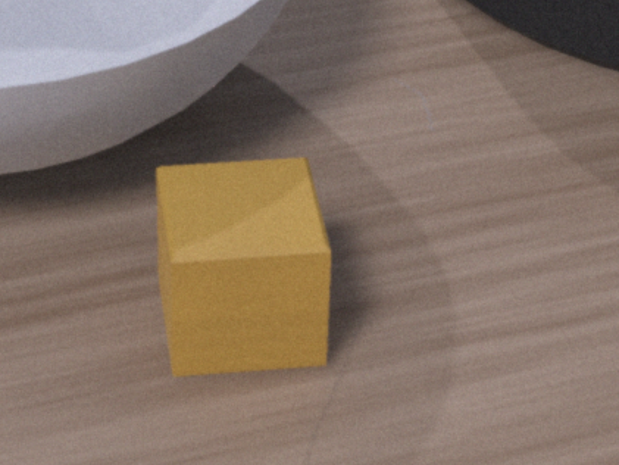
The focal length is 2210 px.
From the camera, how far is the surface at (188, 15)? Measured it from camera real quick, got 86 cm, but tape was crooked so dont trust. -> 41.9 cm
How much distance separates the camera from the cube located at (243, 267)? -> 33.8 cm
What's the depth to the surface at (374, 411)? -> 34.5 cm
